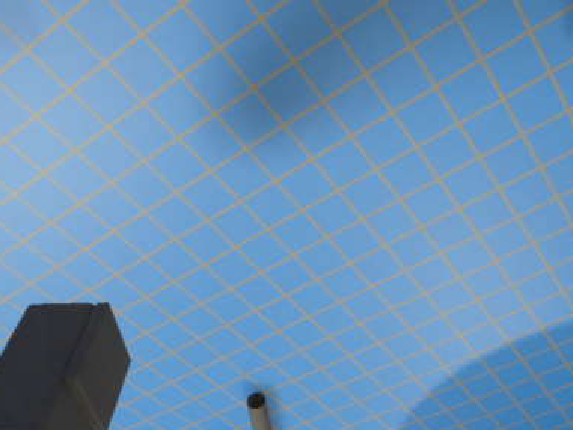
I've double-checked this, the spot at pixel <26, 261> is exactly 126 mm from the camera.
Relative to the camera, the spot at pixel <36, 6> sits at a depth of 91 mm.
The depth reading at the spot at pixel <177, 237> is 119 mm.
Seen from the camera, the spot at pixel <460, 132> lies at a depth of 99 mm.
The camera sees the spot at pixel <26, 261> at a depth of 126 mm.
